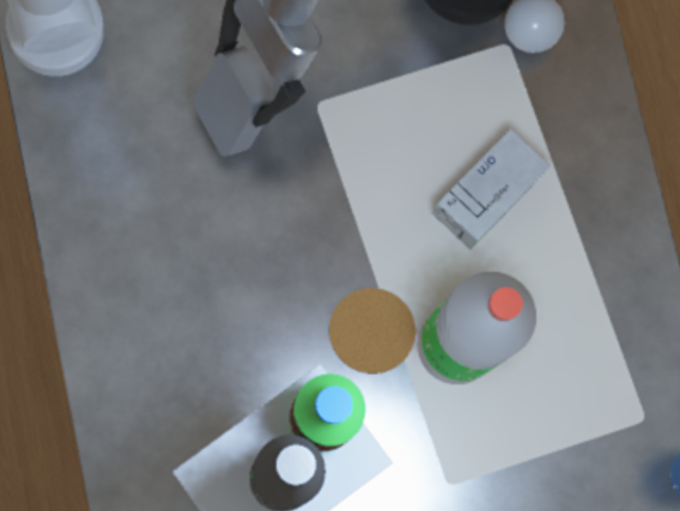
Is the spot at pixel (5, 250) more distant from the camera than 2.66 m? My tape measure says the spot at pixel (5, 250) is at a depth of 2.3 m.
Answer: No
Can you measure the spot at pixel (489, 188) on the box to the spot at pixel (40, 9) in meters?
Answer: 0.43 m
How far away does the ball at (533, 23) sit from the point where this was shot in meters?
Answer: 1.55 m
